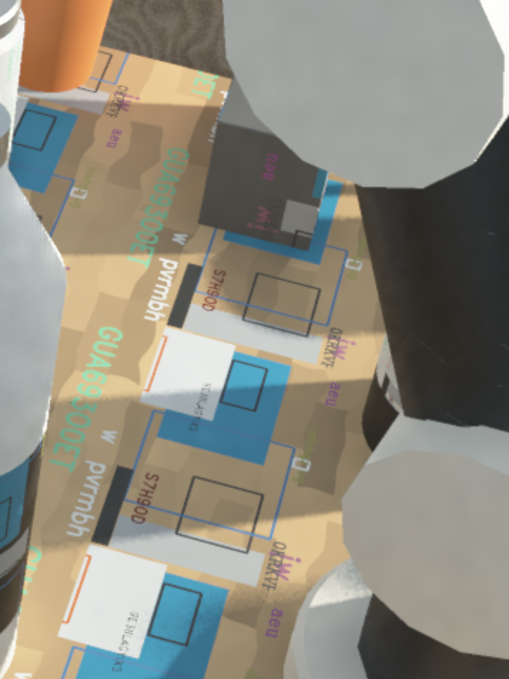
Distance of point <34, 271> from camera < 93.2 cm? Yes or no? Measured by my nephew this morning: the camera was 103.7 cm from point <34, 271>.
no
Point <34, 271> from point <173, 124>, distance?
I get 61.2 cm.
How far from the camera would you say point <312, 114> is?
The depth is 97.6 cm.
